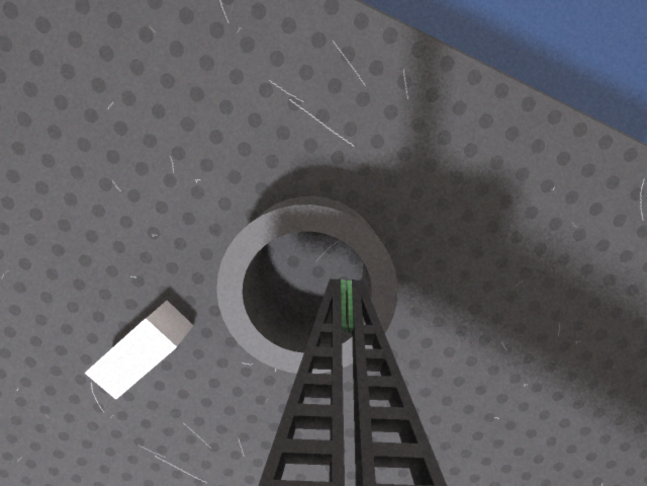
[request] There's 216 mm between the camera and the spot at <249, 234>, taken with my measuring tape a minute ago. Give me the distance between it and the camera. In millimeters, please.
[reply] 216 mm
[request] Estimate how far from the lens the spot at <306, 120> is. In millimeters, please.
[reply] 253 mm
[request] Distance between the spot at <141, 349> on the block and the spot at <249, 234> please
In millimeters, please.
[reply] 141 mm
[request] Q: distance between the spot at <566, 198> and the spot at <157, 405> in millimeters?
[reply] 412 mm
